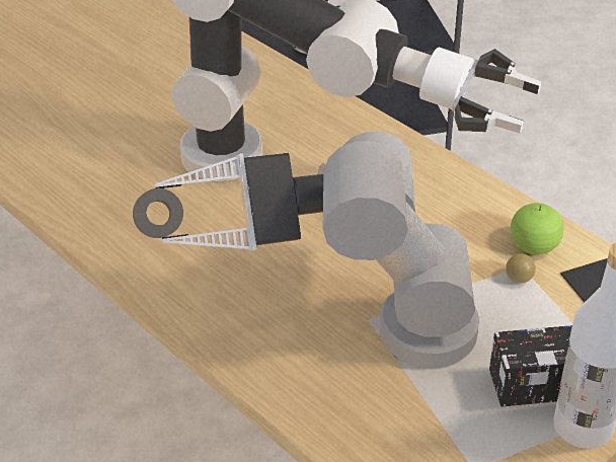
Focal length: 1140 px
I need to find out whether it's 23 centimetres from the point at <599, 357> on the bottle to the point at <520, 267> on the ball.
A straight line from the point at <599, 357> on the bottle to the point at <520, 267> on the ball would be 32 centimetres long.
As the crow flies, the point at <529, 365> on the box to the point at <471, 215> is 38 centimetres.
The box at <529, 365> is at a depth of 144 centimetres.
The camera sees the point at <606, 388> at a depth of 136 centimetres.
